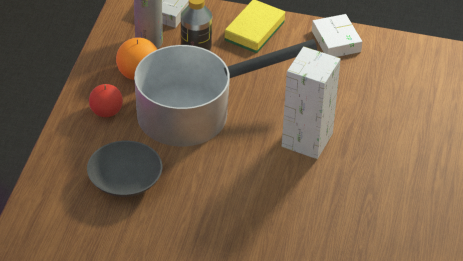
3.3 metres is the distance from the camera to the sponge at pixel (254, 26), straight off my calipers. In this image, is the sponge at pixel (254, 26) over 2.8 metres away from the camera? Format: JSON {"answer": true}
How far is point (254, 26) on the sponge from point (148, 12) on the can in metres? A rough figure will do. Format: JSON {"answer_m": 0.3}
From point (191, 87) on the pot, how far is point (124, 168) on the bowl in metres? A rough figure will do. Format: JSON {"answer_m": 0.3}
